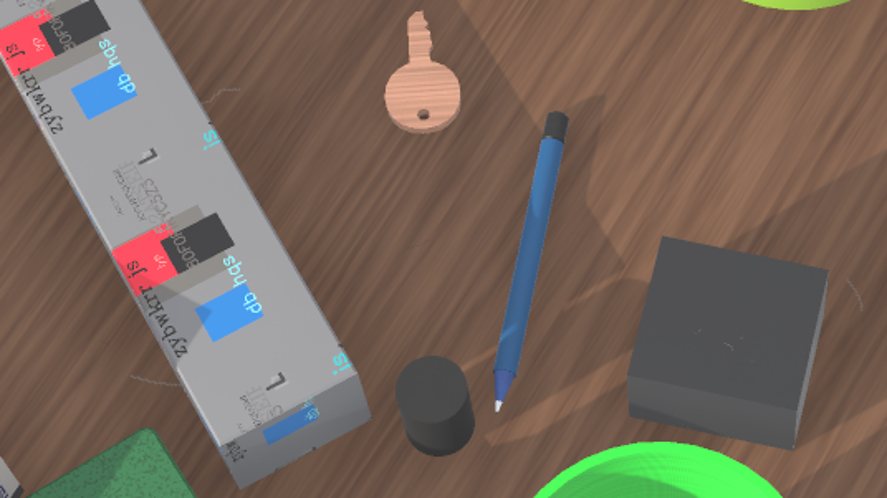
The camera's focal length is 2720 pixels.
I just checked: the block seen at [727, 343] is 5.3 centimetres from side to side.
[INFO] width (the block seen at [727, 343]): 5.3 centimetres
